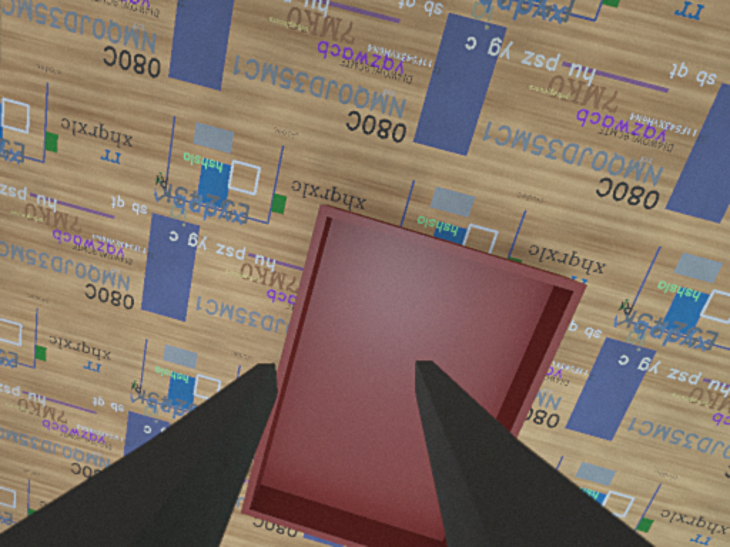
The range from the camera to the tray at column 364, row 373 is 0.283 m.
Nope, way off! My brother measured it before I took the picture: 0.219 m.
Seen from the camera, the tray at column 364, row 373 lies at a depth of 0.219 m.
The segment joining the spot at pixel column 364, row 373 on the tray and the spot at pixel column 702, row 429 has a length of 0.219 m.
